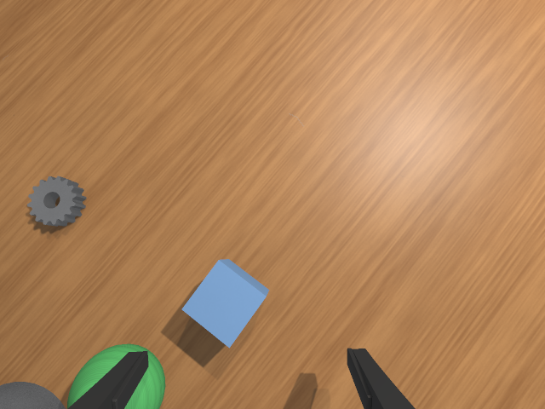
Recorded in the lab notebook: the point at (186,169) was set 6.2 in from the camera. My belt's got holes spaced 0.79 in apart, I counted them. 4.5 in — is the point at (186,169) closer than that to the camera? No.
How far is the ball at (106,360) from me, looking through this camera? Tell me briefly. 4.7 in from the camera.
